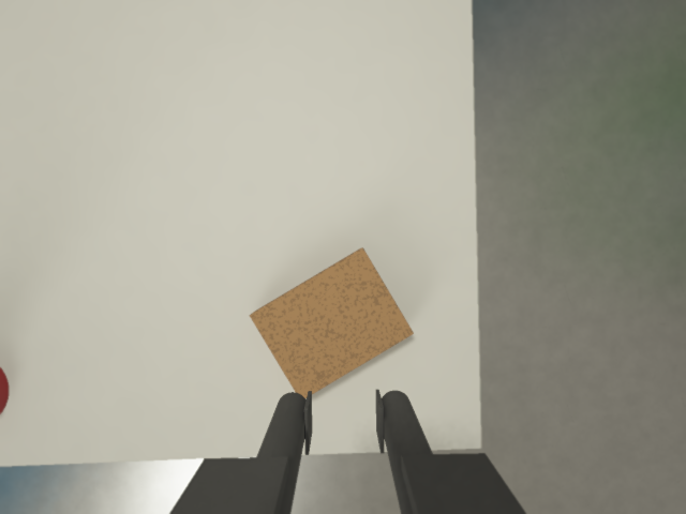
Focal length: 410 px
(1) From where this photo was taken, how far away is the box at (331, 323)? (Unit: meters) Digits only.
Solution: 0.46
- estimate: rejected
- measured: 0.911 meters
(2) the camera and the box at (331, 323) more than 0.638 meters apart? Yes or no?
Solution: yes
